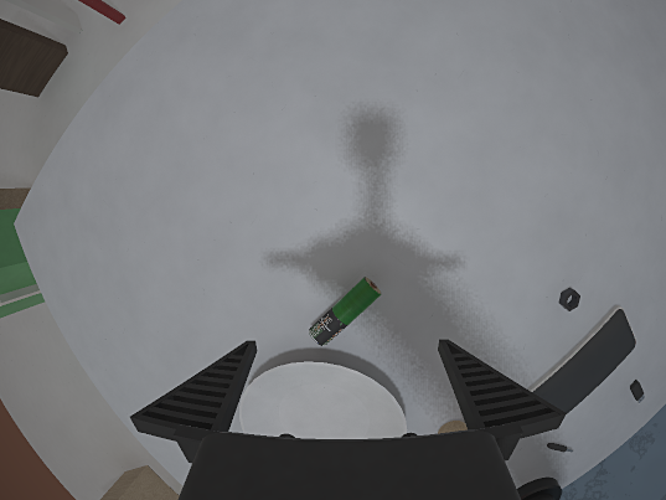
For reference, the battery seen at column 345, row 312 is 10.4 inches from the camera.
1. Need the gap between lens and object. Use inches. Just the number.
10.4
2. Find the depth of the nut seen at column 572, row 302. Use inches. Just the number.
10
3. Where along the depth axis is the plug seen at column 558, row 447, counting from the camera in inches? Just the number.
10.9
